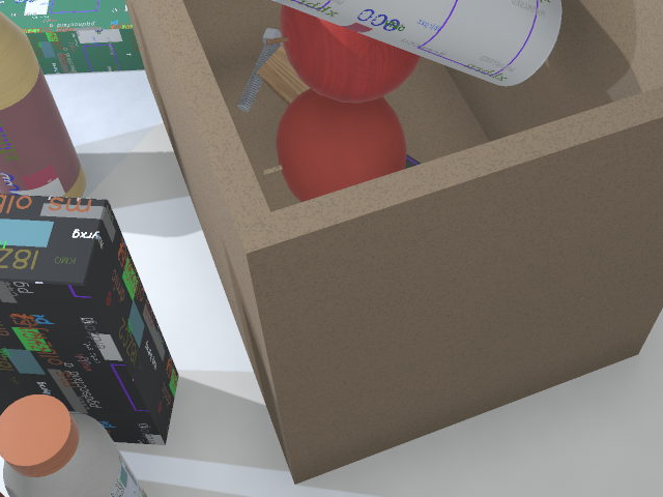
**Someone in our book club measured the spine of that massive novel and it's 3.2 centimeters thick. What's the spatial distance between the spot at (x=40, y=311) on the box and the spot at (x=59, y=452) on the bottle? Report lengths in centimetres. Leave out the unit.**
5.6

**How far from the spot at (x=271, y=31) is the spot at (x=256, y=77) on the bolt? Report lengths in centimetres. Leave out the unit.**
3

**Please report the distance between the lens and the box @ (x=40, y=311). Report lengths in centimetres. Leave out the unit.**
38.2

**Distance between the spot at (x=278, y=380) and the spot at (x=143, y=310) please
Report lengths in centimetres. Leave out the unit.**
9.3

